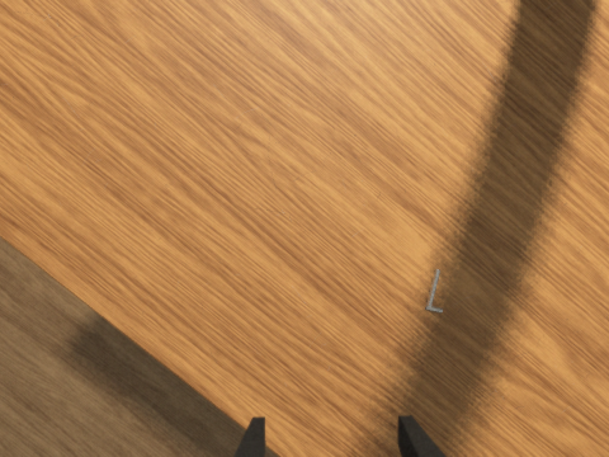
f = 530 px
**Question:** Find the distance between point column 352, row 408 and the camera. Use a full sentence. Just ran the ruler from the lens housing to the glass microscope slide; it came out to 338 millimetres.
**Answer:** The scene depth at point column 352, row 408 is 446 millimetres.

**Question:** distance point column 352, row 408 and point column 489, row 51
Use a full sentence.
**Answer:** From point column 352, row 408 to point column 489, row 51 it is 313 millimetres.

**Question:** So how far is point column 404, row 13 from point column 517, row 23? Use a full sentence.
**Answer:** From point column 404, row 13 to point column 517, row 23 it is 90 millimetres.

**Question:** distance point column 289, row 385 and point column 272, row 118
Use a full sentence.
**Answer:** In the real scene, point column 289, row 385 and point column 272, row 118 are separated by 221 millimetres, point to point.

